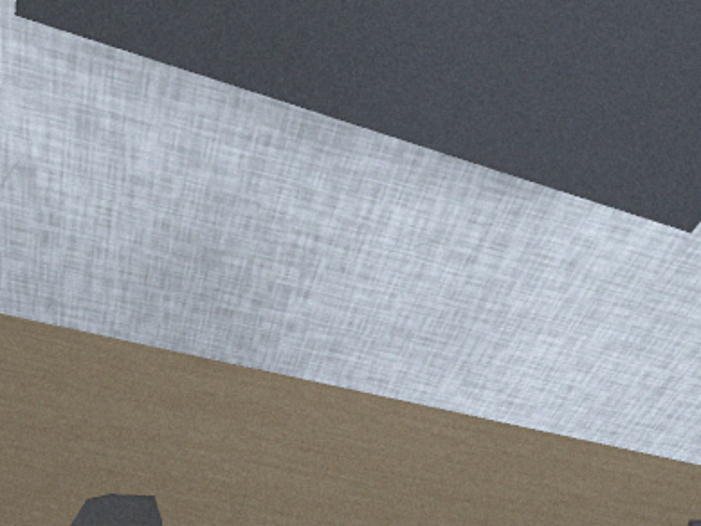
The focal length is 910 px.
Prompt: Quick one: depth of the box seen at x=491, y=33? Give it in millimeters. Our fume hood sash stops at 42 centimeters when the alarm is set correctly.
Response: Measured from the camera, the box seen at x=491, y=33 is 192 mm away.

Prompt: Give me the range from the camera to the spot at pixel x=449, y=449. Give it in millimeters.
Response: The spot at pixel x=449, y=449 is at a depth of 1774 mm.

